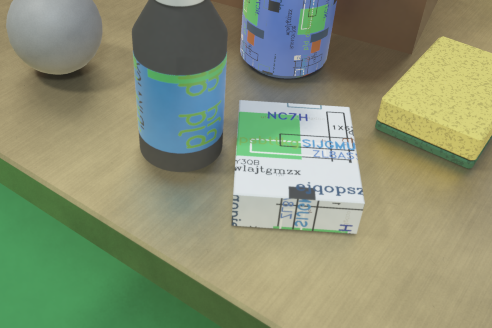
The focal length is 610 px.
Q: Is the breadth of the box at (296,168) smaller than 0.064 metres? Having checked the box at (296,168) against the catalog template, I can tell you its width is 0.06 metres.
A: yes
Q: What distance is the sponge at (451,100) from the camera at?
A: 0.343 metres
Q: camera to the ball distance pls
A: 0.346 metres
